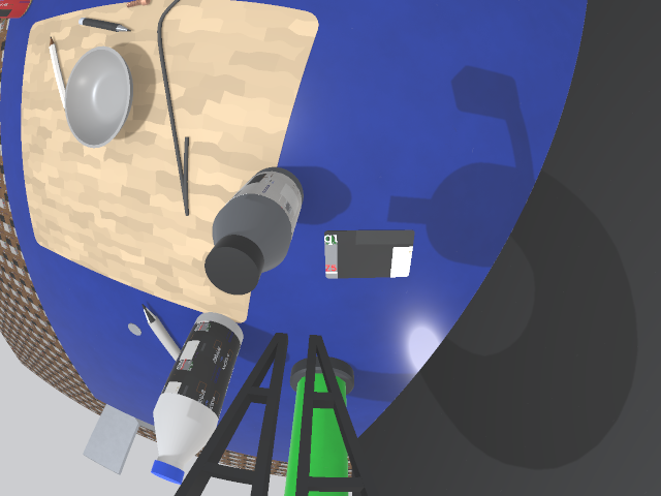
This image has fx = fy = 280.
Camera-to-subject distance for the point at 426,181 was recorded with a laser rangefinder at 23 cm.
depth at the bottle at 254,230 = 14.6 cm
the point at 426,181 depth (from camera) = 23 cm
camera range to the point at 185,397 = 20.8 cm
